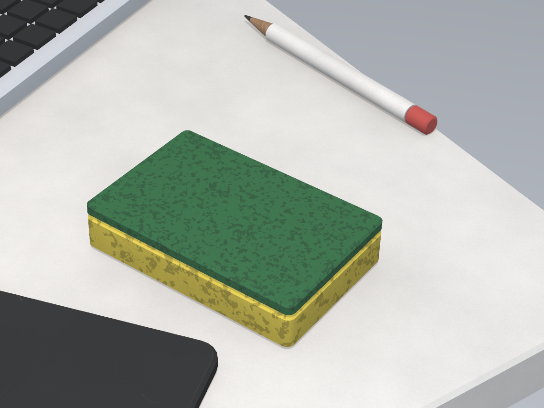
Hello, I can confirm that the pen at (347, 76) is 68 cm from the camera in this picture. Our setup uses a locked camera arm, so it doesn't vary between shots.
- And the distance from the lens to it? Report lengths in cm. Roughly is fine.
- 68 cm
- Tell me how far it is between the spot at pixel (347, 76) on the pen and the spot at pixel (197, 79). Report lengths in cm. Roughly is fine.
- Roughly 8 cm
